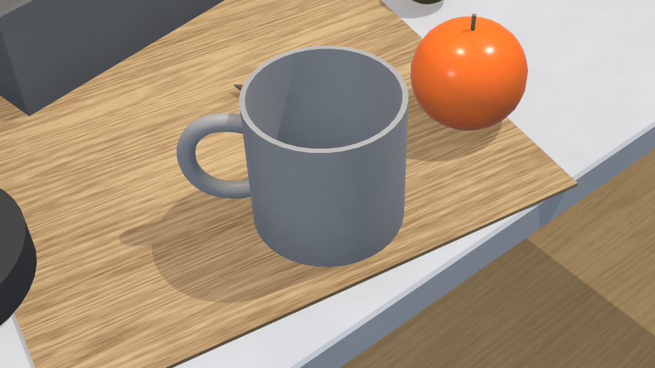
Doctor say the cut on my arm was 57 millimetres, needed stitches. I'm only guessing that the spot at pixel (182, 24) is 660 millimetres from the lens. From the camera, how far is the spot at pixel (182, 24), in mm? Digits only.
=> 670
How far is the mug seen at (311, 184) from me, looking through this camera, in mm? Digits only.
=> 461
